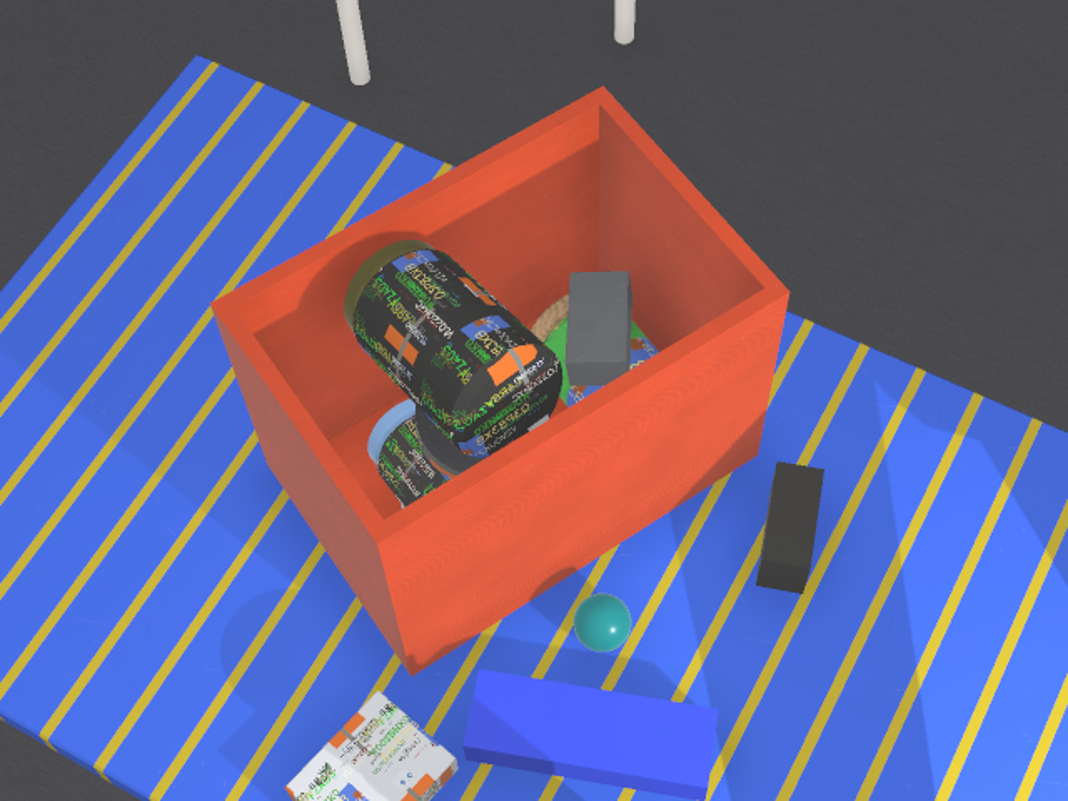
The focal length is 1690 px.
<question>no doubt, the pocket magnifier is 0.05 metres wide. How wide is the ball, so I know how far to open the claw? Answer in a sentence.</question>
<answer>The width across the ball works out to 0.04 metres.</answer>
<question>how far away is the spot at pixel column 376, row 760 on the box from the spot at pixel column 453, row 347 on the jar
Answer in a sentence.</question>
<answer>Between the spot at pixel column 453, row 347 on the jar and the spot at pixel column 376, row 760 on the box, the distance is 0.29 metres.</answer>
